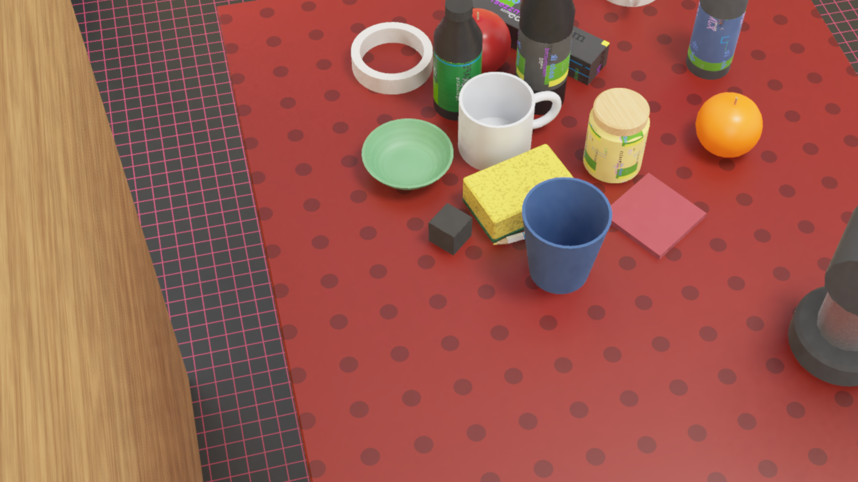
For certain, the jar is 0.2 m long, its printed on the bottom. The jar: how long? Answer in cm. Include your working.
Actual size: about 20.0 cm (as stated)
Answer: 20.0 cm
